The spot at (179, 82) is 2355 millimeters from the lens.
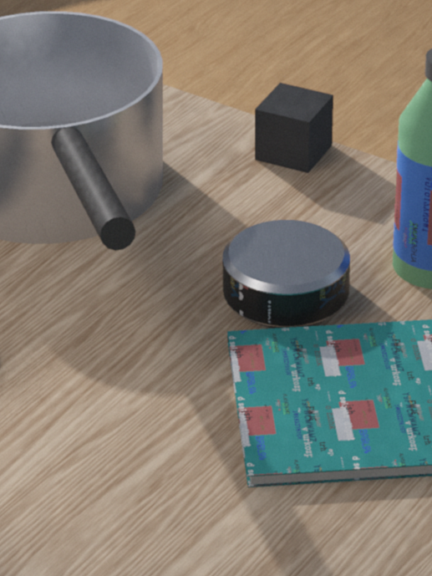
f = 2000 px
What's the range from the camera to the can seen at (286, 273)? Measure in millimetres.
The scene depth at the can seen at (286, 273) is 954 millimeters.
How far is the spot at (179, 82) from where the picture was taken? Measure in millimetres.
The spot at (179, 82) is at a depth of 2355 millimeters.
